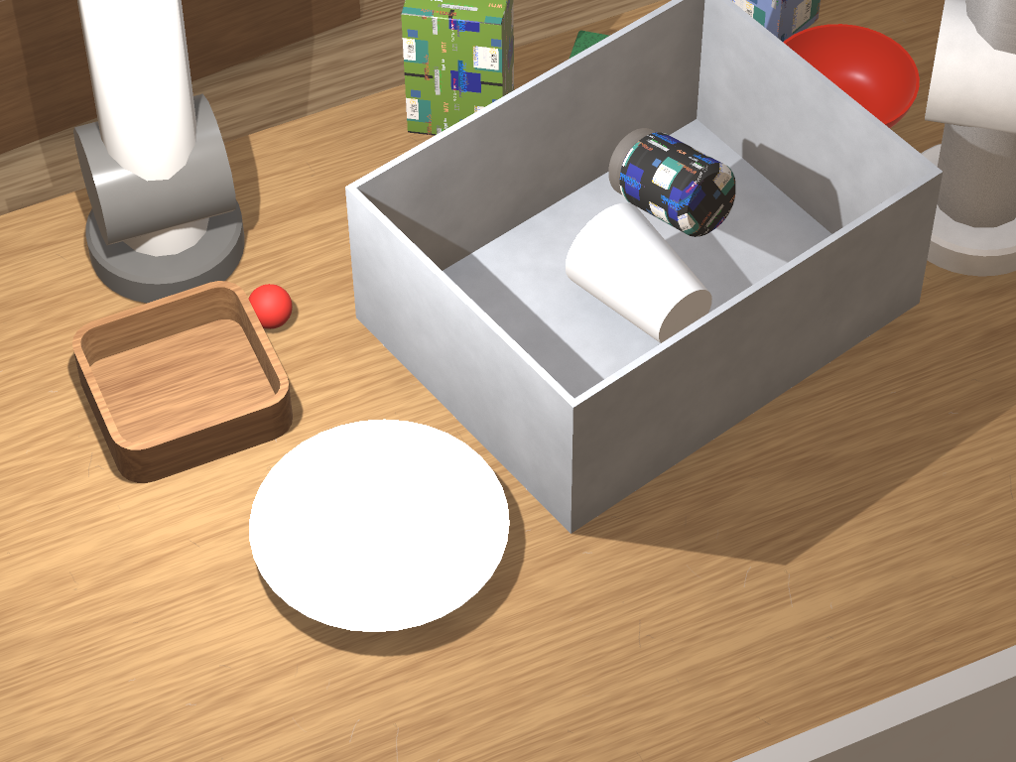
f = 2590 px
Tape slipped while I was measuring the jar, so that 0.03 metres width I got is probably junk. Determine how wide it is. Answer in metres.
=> Approximately 0.07 metres.
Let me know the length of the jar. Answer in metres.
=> 0.11 metres, roughly.
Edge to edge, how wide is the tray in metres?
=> I'd say 0.16 metres.
